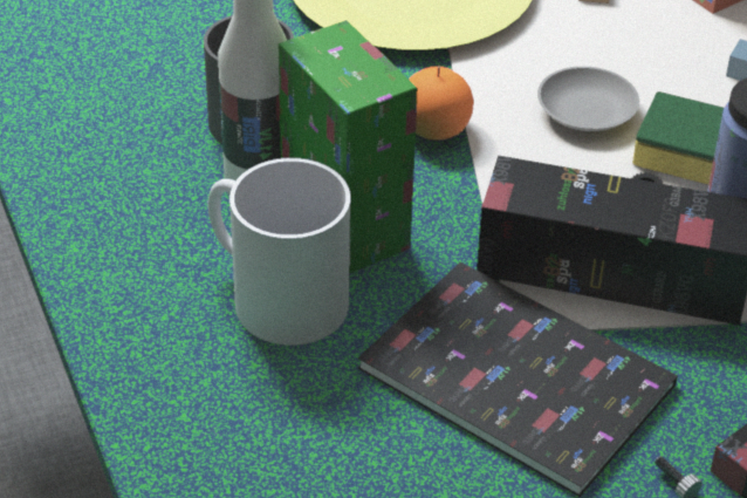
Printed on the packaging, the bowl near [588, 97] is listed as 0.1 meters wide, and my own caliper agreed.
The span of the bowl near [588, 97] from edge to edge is 0.1 meters.
